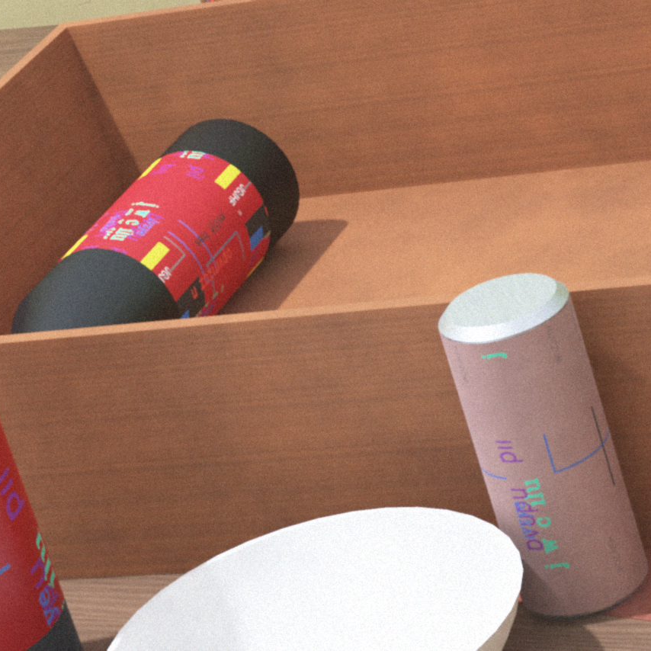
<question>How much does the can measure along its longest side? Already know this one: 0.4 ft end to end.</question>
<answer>0.4 ft</answer>
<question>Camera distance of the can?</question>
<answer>3.8 ft</answer>
